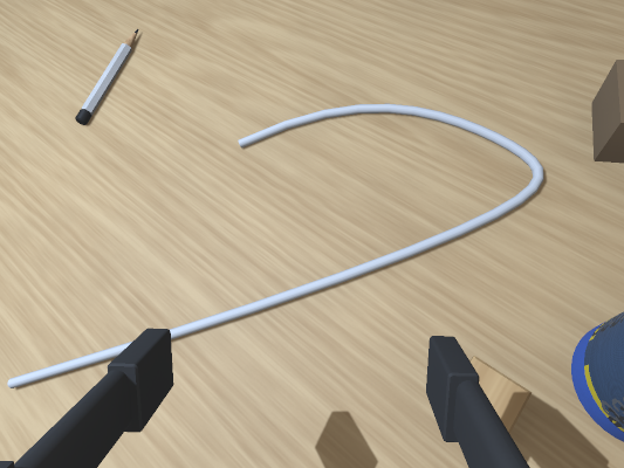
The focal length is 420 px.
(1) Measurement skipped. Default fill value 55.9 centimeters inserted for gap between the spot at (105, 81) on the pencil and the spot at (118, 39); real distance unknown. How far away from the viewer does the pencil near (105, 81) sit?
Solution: 30.8 centimeters
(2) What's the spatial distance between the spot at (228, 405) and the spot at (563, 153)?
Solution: 21.4 centimeters
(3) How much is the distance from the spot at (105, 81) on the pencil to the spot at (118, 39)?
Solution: 5.2 centimeters
